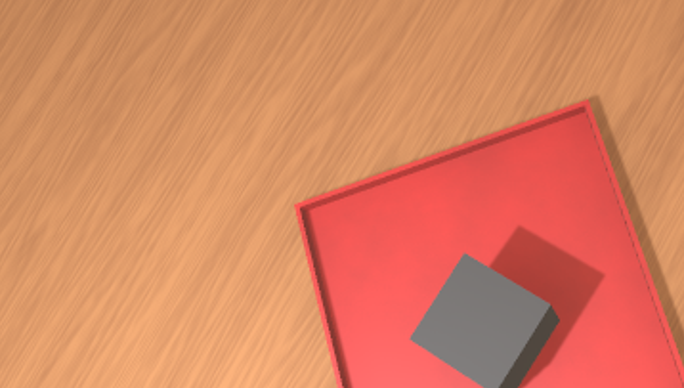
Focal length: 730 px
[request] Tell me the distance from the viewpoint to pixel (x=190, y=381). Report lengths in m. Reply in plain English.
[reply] The distance from the camera to pixel (x=190, y=381) is 0.505 metres.
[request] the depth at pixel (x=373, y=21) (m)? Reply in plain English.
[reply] Relative to the camera, pixel (x=373, y=21) sits at a depth of 0.539 metres.
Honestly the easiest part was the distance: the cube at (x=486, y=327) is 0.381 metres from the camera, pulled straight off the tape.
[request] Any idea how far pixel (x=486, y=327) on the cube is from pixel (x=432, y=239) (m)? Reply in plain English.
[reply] The vector from pixel (x=486, y=327) on the cube to pixel (x=432, y=239) has a length of 0.099 metres.
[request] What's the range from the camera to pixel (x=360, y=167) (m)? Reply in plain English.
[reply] Measured from the camera, pixel (x=360, y=167) is 0.508 metres away.
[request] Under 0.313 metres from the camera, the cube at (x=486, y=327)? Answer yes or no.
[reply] no
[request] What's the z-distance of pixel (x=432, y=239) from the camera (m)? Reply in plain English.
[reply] Relative to the camera, pixel (x=432, y=239) sits at a depth of 0.469 metres.
